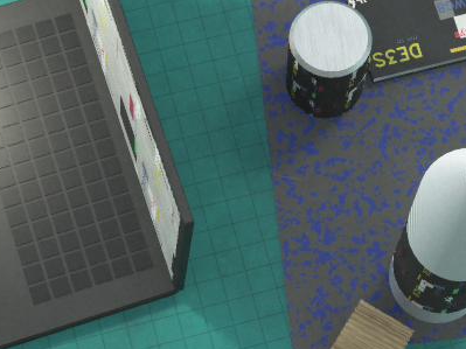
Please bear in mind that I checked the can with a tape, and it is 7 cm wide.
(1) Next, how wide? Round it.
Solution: 7 cm
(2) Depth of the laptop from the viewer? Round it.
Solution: Around 128 cm
